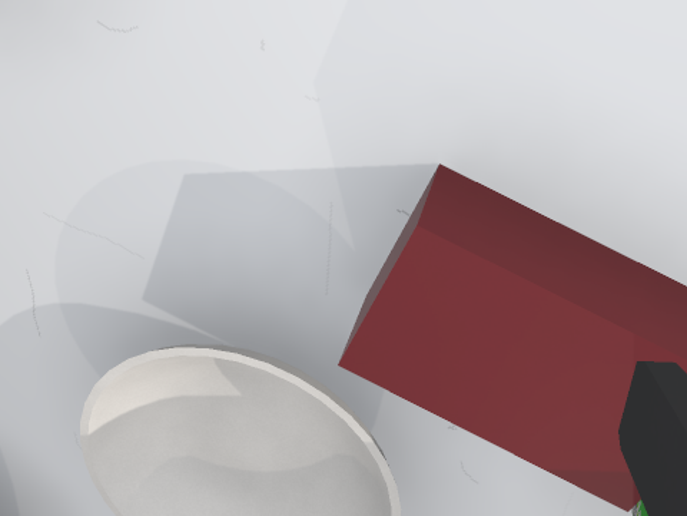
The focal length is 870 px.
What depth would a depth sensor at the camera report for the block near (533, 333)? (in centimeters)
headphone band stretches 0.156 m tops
21.2cm
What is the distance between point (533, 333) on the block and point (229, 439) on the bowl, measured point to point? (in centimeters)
13.1cm
